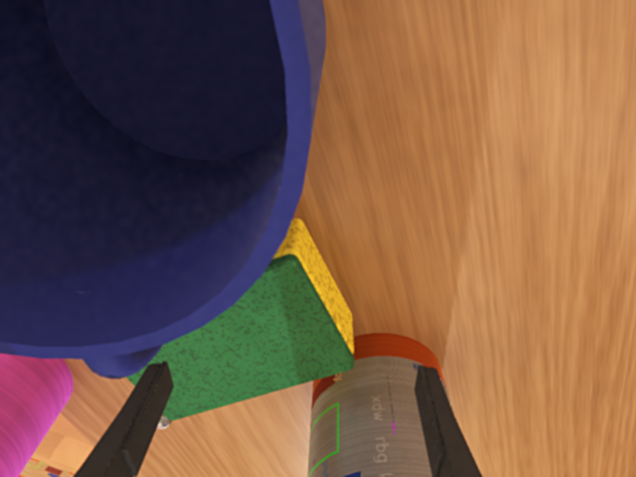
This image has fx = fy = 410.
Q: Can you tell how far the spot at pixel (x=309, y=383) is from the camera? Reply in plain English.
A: The camera sees the spot at pixel (x=309, y=383) at a depth of 218 millimeters.
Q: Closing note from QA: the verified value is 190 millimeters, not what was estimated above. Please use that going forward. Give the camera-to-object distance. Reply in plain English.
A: The distance between the lens and the spot at pixel (x=309, y=383) is 190 millimeters.
